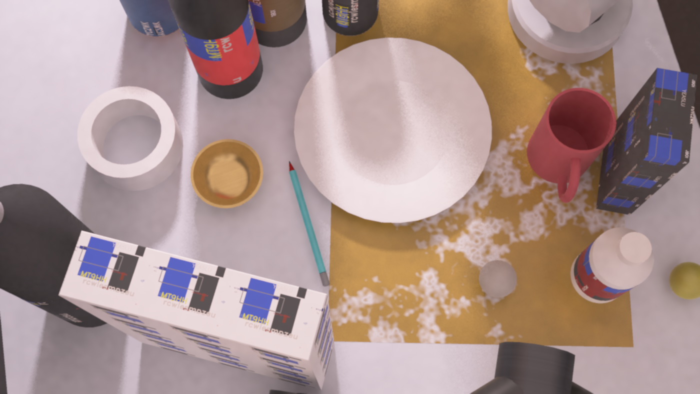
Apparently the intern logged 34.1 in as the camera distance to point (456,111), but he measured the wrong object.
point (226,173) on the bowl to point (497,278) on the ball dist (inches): 12.6
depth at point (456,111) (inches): 39.8
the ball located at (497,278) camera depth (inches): 36.4
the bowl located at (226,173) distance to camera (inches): 39.2
